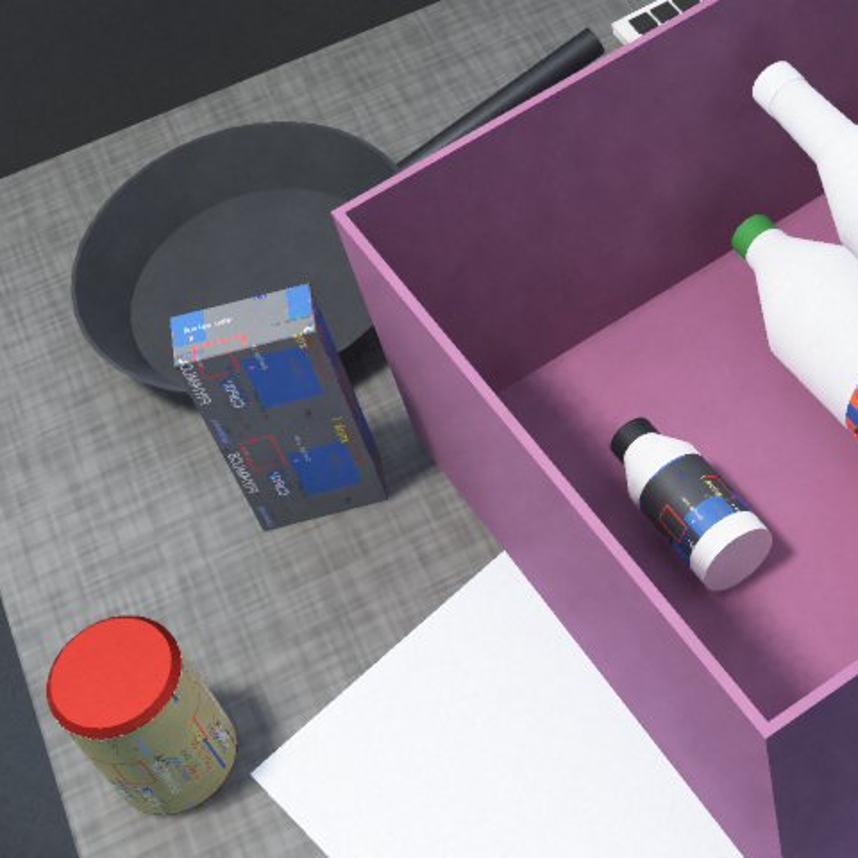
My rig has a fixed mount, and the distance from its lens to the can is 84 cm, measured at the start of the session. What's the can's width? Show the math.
Depth ≈ 84.0 cm (from the question)
Edges: (91, 759), (195, 671)
Apparent span = √((195 - 91)² + (759 - 671)²) = 136 px
Focal length ≈ 1820 px
Actual span = depth × apparent span / focal length = 84.0 × 136 / 1820 = 6.3 cm
